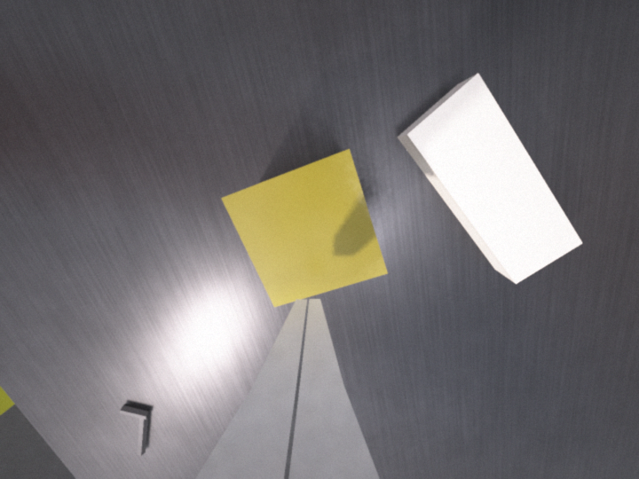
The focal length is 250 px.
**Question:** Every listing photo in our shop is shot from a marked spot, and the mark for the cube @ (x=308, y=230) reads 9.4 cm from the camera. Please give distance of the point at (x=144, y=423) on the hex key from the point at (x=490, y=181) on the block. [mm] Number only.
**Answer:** 294

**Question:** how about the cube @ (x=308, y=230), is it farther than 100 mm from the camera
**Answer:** Nope.

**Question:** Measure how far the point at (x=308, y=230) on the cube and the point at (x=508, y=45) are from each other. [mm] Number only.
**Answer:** 126

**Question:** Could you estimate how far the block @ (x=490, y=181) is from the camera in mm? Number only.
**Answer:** 116

